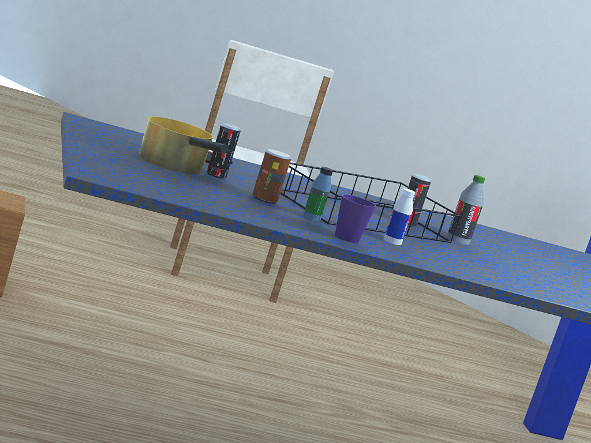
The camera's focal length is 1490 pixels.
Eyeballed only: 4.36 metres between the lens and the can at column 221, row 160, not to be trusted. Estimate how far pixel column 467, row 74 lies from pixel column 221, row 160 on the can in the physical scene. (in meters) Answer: 2.9 m.
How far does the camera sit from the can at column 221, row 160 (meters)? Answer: 3.74 m.
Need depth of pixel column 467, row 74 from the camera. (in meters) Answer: 6.44 m.
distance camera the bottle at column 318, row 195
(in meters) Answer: 3.6 m.
